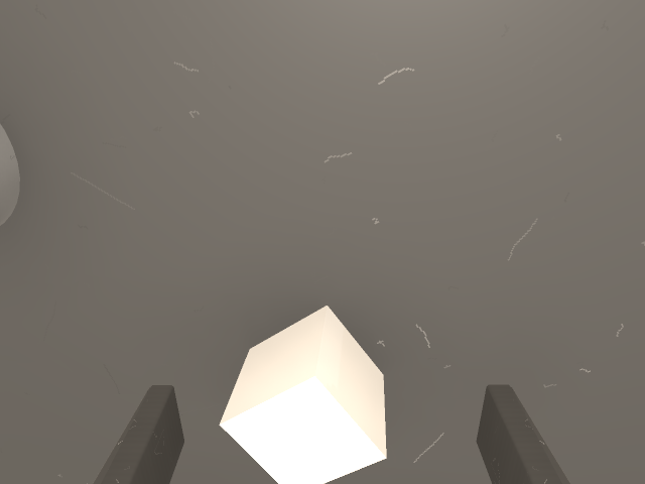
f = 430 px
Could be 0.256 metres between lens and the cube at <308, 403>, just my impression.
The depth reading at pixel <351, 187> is 0.135 metres.
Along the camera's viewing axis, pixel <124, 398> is 0.183 metres out.
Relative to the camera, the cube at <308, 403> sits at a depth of 0.125 metres.
